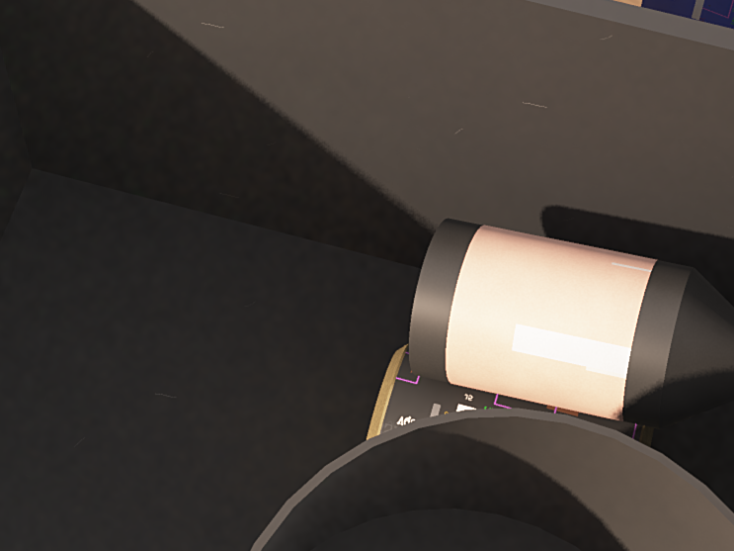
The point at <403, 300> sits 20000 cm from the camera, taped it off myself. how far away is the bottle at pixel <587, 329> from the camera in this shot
73 cm

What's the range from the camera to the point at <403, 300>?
20000 cm can't be right. It looks like about 88.5 cm.

